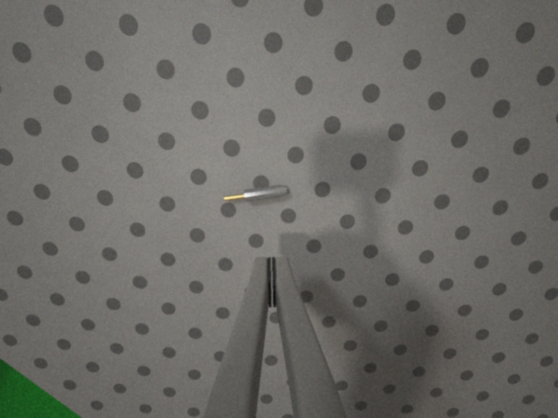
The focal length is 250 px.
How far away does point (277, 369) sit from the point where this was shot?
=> Around 10.3 in.
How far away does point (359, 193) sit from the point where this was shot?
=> Around 8.4 in.
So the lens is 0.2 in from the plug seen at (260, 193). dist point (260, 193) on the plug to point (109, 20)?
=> Around 6.5 in.
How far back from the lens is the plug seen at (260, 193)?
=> It looks closer to 7.9 in, so I'd double-check that 0.2 in.
